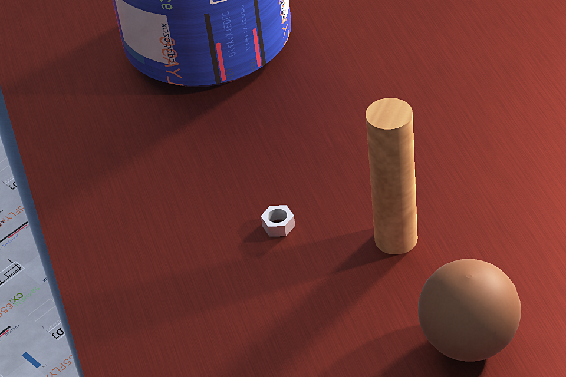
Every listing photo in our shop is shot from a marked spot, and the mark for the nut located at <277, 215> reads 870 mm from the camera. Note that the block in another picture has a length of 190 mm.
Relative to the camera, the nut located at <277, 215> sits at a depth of 870 mm.
